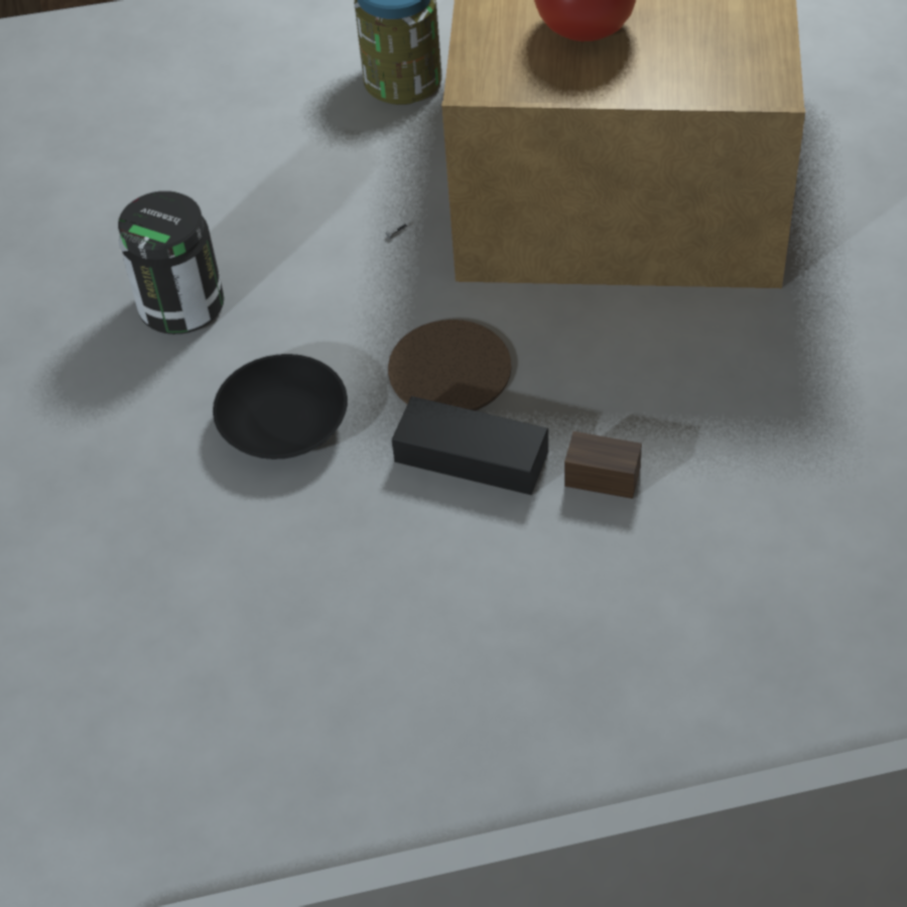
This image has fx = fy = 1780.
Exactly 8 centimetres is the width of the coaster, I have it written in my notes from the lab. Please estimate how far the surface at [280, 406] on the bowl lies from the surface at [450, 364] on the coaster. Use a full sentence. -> A straight line from the surface at [280, 406] on the bowl to the surface at [450, 364] on the coaster would be 11 centimetres long.
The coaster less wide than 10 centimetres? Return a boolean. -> True
